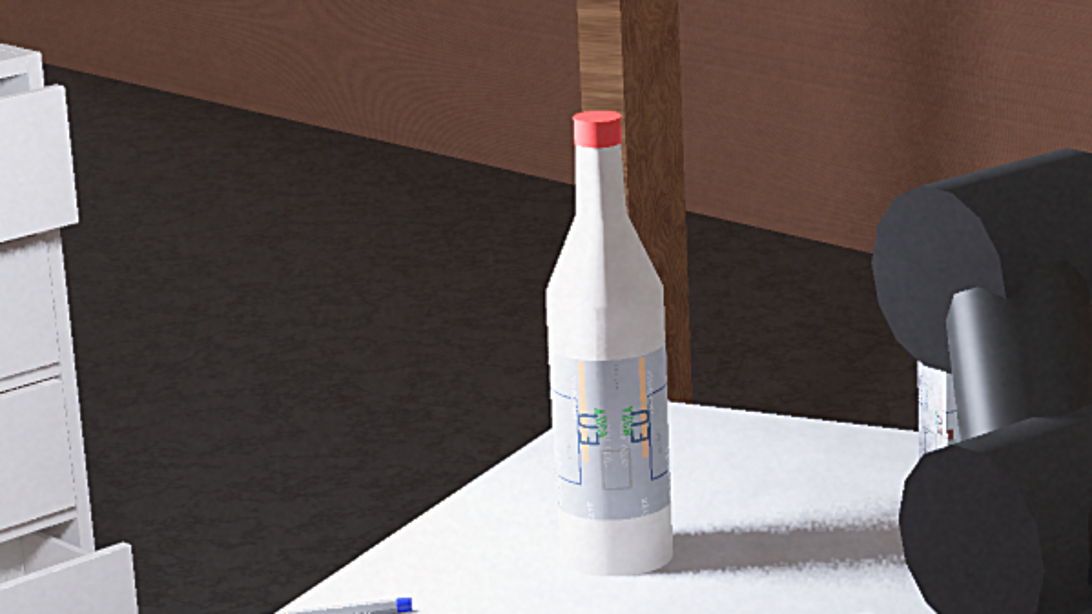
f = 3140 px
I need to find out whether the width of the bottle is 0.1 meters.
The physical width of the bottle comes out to 0.07 meters.
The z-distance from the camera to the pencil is 2.02 meters.
